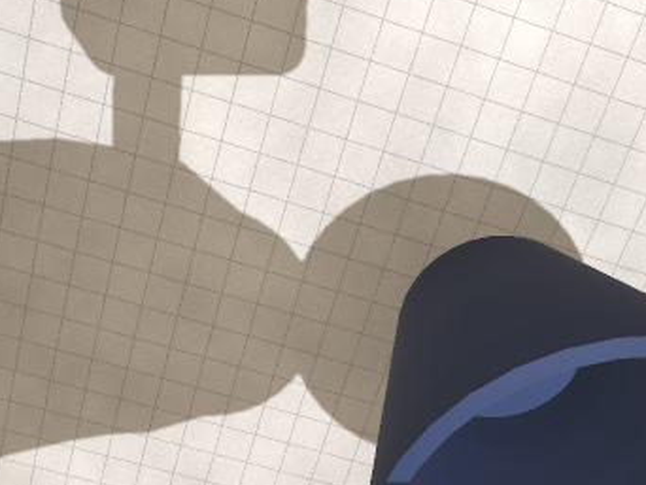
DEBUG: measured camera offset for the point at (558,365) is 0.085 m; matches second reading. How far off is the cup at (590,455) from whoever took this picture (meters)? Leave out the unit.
0.16
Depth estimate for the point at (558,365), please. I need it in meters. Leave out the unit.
0.085
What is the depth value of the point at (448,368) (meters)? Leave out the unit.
0.101
